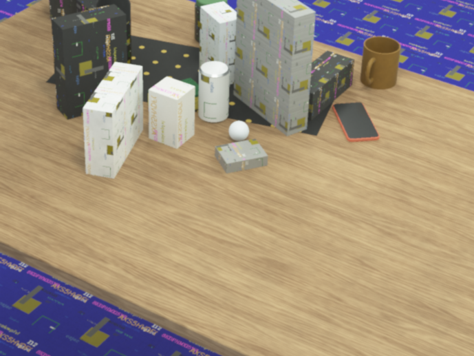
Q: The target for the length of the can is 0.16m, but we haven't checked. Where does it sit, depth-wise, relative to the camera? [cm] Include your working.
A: Actual span ≈ 13.4 cm
Edge pixels: (213, 122), (214, 61)
Apparent span = √((214 - 213)² + (122 - 61)²) = 61 px
Focal length ≈ 1160 px
Depth = focal length · actual span / apparent span = 1160 · 13.4 / 61 = 254.8 cm
